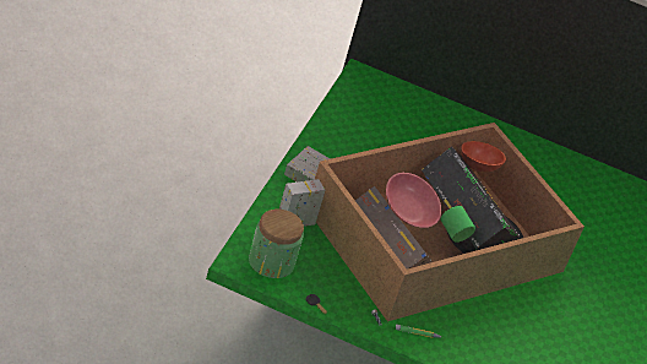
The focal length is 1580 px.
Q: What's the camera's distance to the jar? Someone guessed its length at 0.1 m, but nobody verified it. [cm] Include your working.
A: Real size ≈ 12.0 cm
Edges: (268, 275), (285, 210)
Size in pixels = √((285 - 268)² + (275 - 210)²) = 67 px
Distance from the camera = focal length × real size / size in pixels = 1580 × 12.0 / 67 = 283.0 cm
